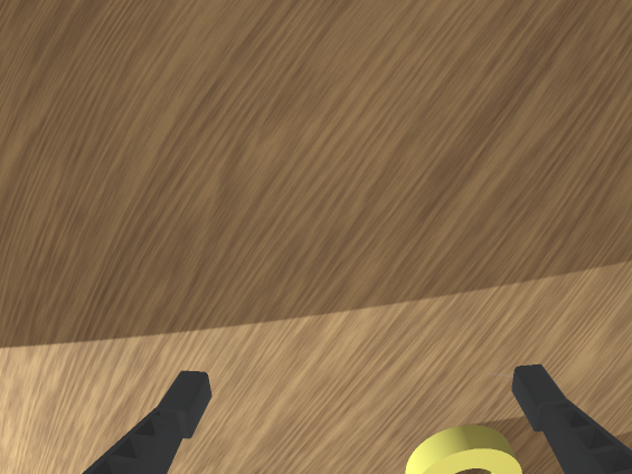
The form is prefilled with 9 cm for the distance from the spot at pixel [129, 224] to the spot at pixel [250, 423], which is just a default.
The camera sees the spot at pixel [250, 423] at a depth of 21 cm.
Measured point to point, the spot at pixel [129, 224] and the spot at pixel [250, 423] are 11 cm apart.
